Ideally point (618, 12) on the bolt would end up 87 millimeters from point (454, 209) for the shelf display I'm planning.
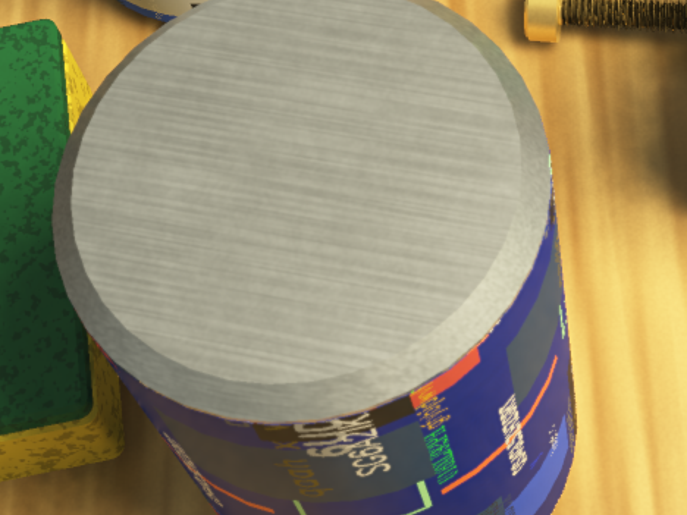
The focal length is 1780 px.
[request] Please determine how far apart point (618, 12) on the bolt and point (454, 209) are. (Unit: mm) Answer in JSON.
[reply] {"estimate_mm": 142}
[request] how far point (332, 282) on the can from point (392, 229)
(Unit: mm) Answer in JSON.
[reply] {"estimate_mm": 11}
